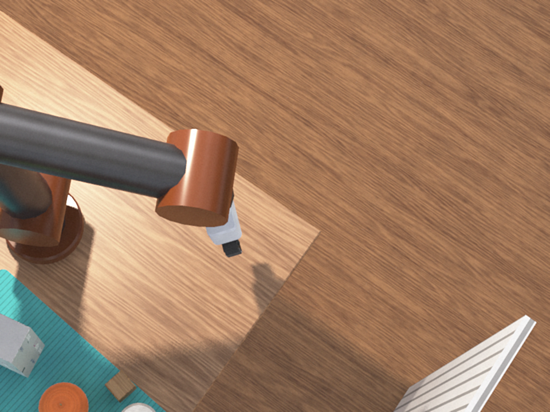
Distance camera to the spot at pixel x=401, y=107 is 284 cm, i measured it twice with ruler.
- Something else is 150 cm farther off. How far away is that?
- Going by the figure you gave, it's 434 cm.
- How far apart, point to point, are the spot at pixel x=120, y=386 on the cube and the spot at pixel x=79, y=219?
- Straight line: 30 cm.
